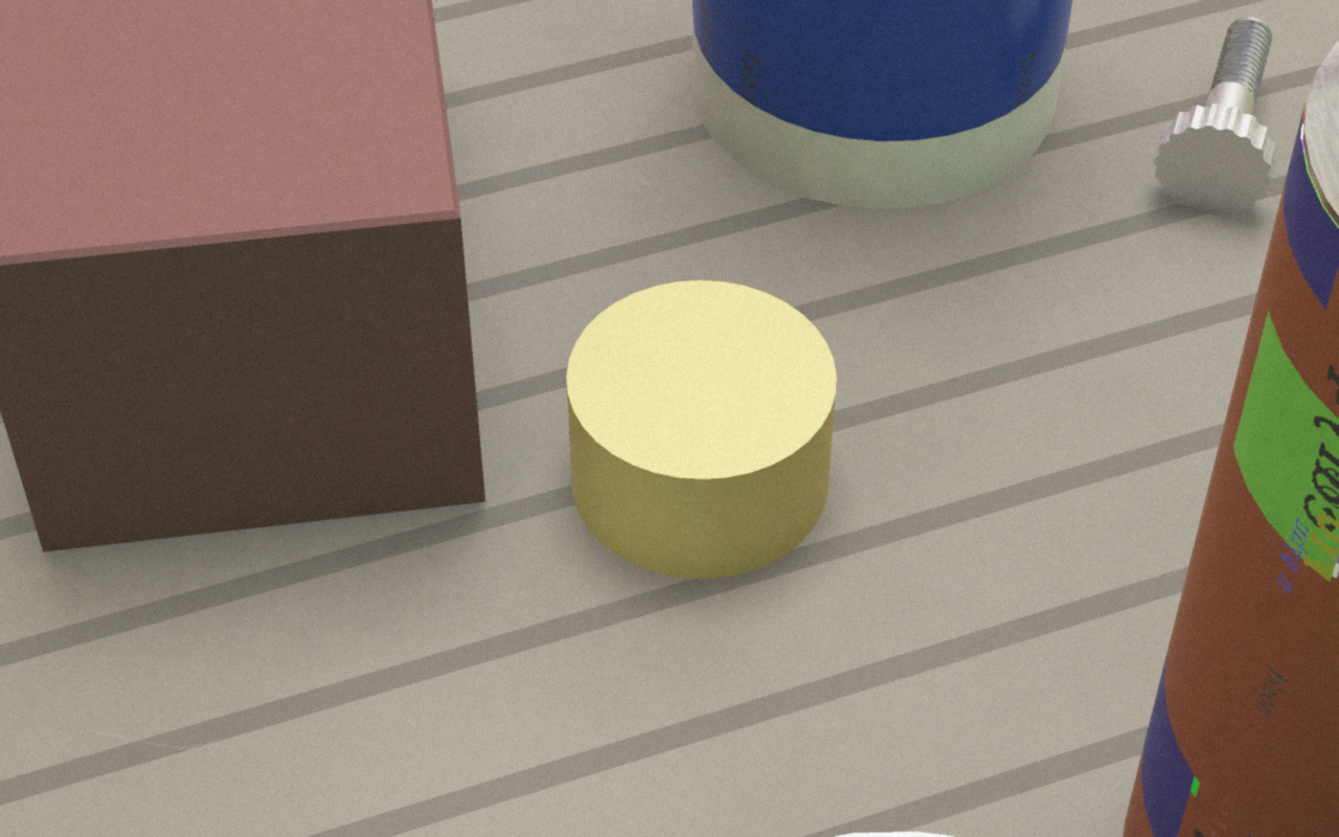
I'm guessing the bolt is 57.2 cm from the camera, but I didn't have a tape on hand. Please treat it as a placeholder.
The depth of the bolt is 39.8 cm.
